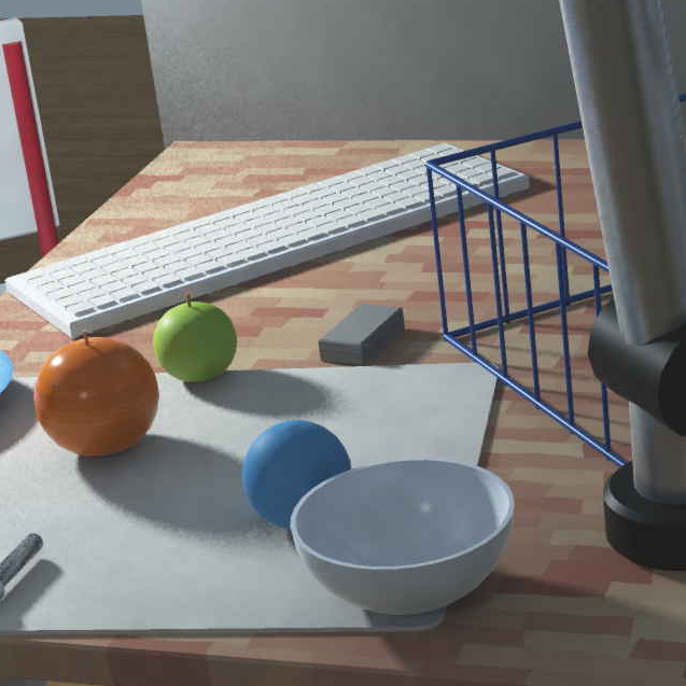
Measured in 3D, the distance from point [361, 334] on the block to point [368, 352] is 15 mm.
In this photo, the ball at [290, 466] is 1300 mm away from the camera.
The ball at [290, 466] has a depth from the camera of 1300 mm.
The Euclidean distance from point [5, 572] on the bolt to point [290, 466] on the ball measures 197 mm.
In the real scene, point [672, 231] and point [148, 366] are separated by 456 mm, point to point.
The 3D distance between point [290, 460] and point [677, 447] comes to 251 mm.
